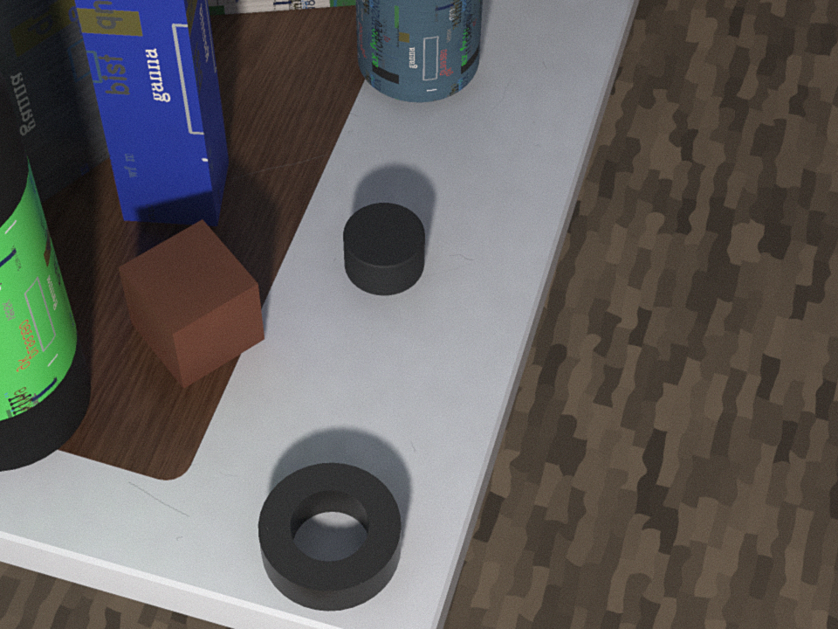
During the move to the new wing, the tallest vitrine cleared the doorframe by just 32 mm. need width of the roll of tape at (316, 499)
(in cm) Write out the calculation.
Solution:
Distance from the camera ≈ 67.7 cm
Opposite edges: (258, 537), (401, 537)
Apparent size = 401 − 258 = 143 px
Focal length ≈ 1680 px
True size = distance from the camera × apparent size / focal length = 67.7 × 143 / 1680 = 5.8 cm
